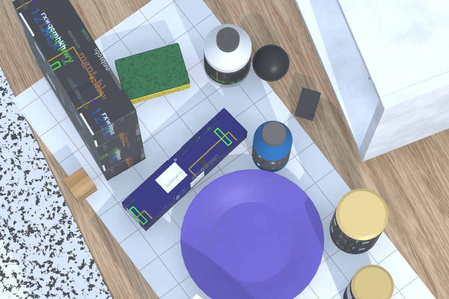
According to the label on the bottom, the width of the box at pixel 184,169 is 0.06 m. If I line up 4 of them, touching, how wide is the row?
0.24 m.
